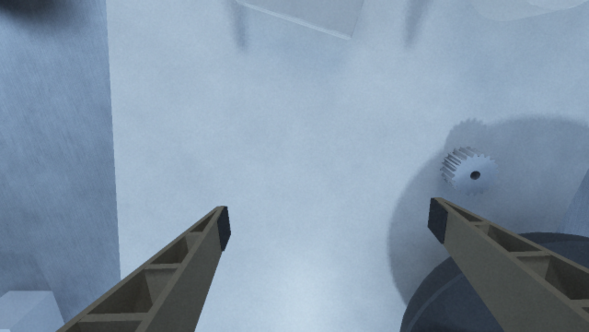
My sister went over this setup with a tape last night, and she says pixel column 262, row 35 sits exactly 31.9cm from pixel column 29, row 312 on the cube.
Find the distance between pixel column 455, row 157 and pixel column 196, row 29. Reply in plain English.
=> I get 20.8cm.
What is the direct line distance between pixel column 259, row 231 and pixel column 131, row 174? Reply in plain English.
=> I get 11.7cm.
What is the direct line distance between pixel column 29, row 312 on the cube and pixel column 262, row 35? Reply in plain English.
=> It's 31.9cm.
